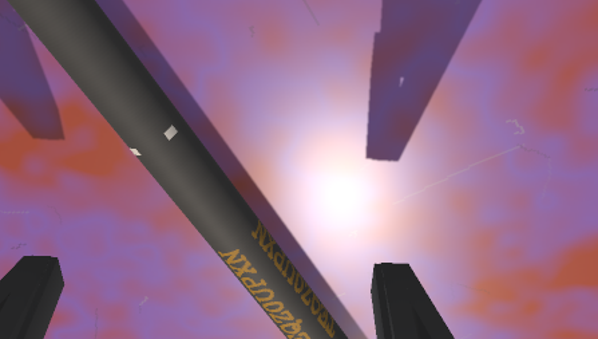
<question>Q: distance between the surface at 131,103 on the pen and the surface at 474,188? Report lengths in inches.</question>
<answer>Approx. 2.2 inches.</answer>
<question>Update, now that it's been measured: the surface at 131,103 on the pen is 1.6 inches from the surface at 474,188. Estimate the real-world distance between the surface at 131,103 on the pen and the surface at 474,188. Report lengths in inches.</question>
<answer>1.6 inches.</answer>
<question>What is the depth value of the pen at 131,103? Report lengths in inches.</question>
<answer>Approx. 2.6 inches.</answer>
